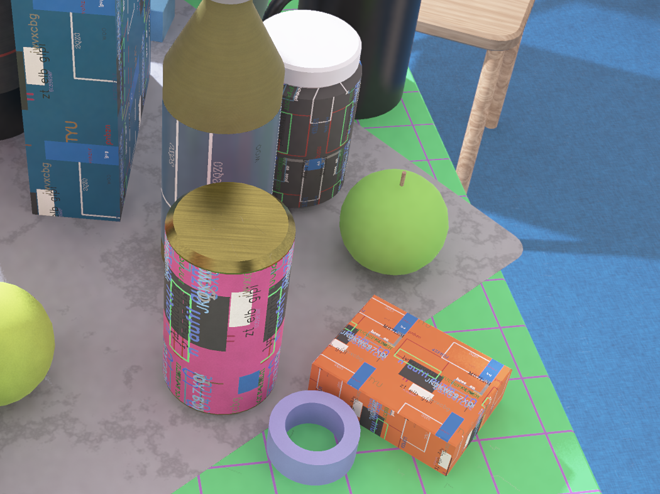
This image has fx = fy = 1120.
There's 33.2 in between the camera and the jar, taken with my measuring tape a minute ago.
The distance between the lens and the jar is 33.2 in.
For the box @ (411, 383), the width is 4.5 in.
